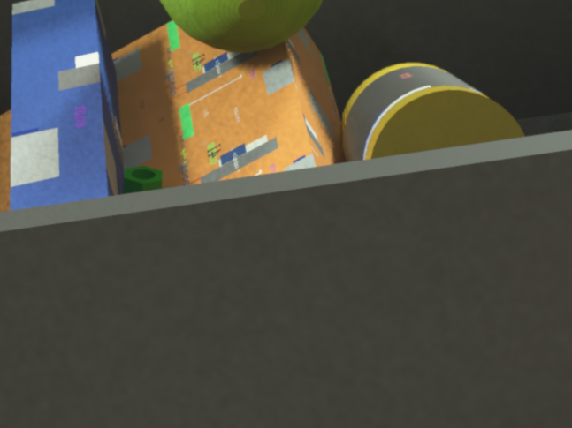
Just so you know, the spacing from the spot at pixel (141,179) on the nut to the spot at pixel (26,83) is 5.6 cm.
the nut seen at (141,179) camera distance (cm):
67.3
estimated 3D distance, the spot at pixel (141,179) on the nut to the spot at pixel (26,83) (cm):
5.6
